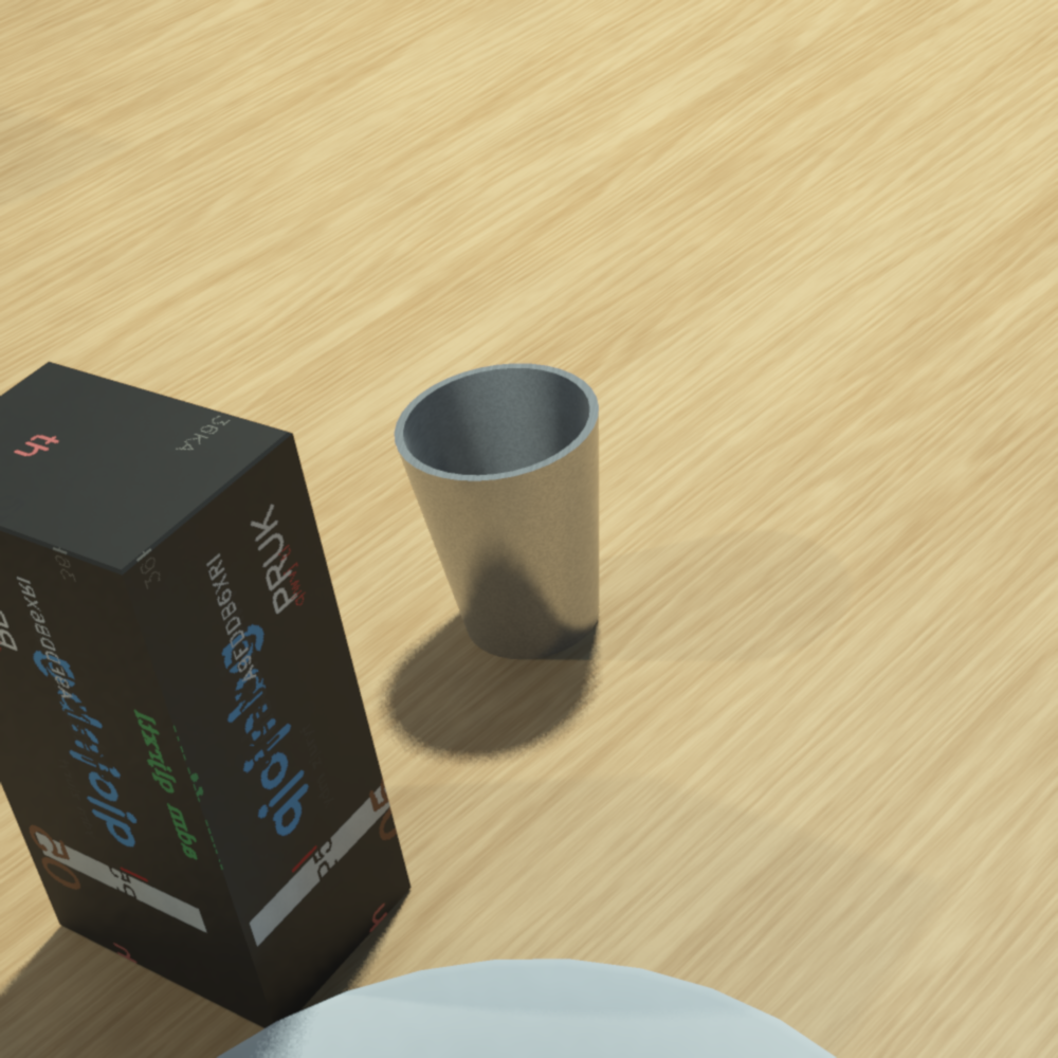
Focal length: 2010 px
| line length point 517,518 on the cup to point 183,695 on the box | 6.8 inches |
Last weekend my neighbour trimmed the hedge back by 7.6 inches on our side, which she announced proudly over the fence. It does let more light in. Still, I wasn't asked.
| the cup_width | 2.3 inches |
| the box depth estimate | 20 inches |
